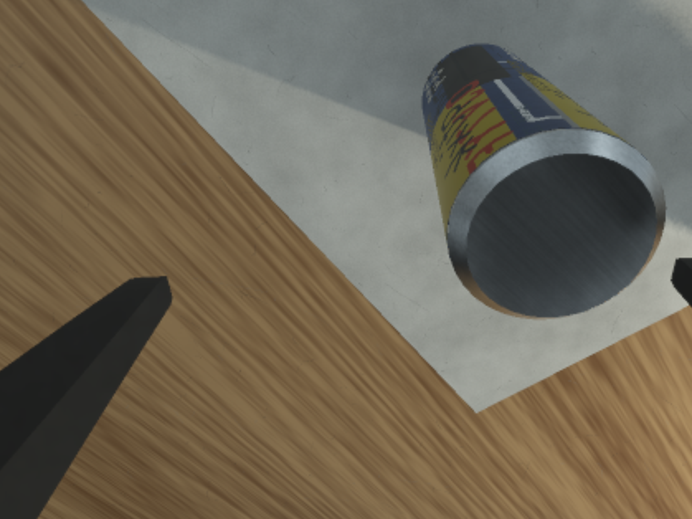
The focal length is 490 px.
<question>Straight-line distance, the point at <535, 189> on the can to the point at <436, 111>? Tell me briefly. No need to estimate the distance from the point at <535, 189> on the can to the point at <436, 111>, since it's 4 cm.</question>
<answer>Straight line: 4 cm.</answer>
